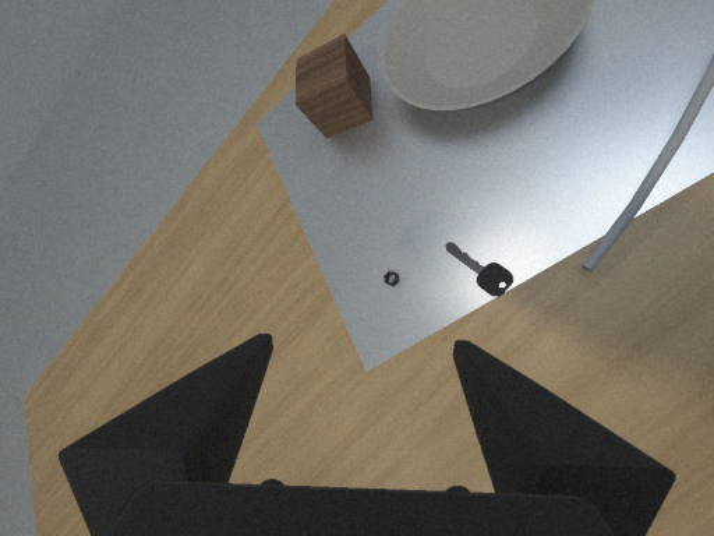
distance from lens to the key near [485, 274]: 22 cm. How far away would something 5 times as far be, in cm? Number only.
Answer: 110
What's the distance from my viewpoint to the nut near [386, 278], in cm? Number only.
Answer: 25.2
